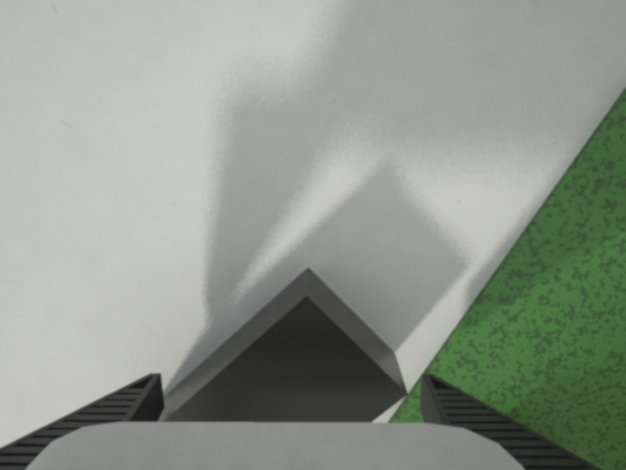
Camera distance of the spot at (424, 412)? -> 13.8 cm
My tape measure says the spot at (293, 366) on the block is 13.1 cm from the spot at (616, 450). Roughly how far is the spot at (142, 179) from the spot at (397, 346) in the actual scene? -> 10.4 cm
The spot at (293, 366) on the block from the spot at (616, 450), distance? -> 13.1 cm
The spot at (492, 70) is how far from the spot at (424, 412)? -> 10.6 cm
